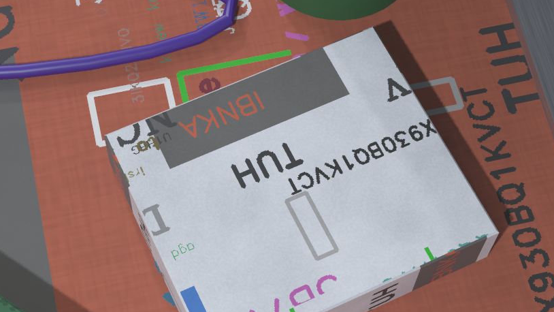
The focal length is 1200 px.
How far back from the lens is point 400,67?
About 0.497 m from the camera.
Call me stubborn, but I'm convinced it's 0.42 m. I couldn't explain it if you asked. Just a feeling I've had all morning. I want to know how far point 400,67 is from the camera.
Maybe 0.497 m.
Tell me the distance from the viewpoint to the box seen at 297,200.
Depth: 0.441 m.
